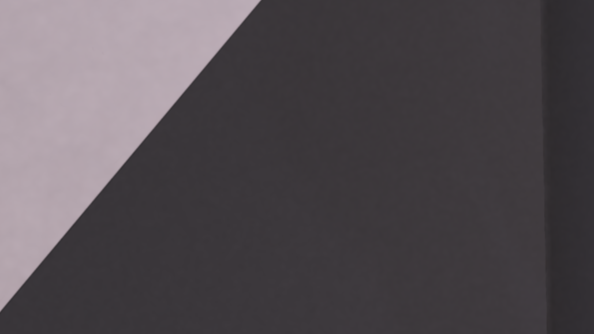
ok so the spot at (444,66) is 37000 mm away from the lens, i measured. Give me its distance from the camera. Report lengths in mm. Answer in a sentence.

It looks closer to 997 mm, so I'd double-check that 37000 mm.

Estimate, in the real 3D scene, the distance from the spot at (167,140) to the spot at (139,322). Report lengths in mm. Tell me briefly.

About 119 mm apart.

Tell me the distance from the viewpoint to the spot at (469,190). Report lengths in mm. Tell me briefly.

Maybe 946 mm.

